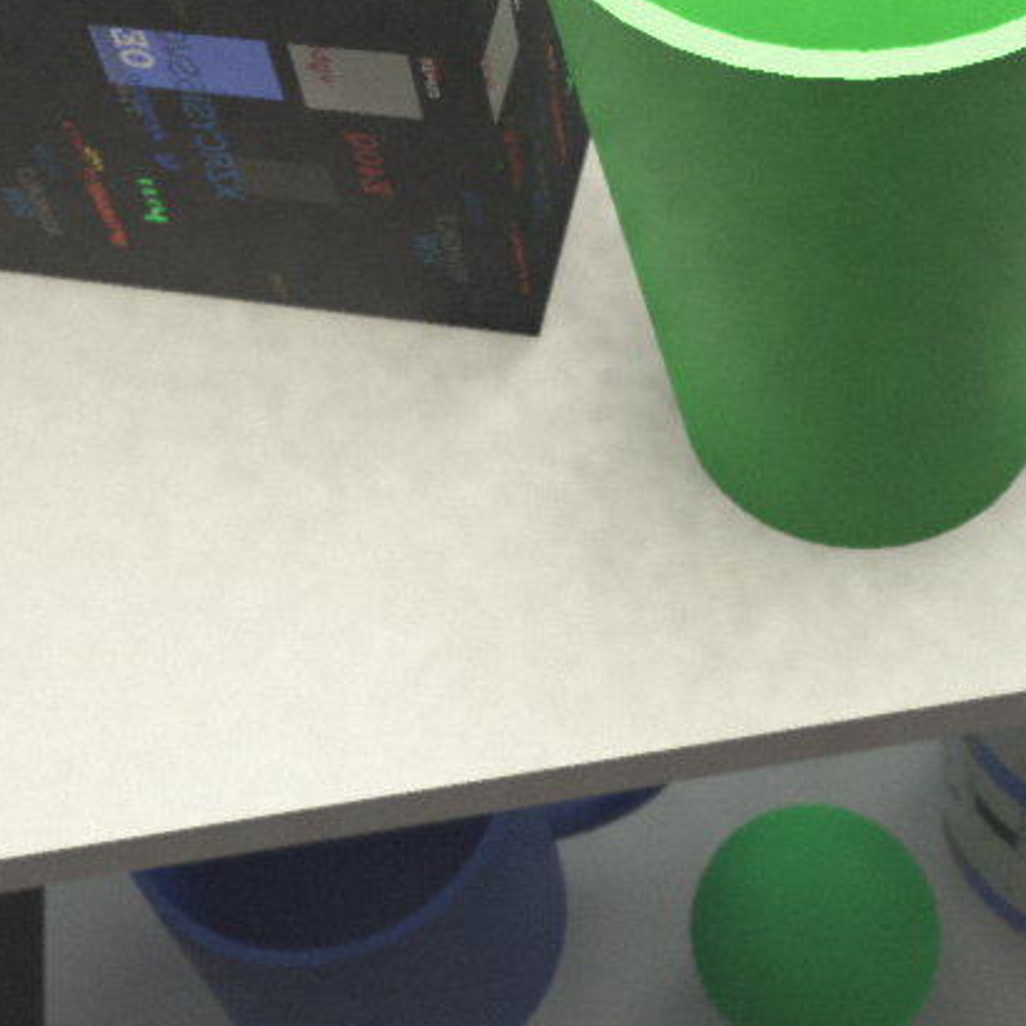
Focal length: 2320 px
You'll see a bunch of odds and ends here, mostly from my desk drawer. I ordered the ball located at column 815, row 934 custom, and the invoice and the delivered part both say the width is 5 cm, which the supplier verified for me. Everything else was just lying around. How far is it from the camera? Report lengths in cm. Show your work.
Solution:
Physical size ≈ 5.0 cm (given)
Edge pixels: (723, 841), (906, 1025)
Apparent size = √((906 − 723)² + (1025 − 841)²) = 260 px
Depth = focal length × physical size / apparent size = 2320 × 5.0 / 260 = 44.6 cm
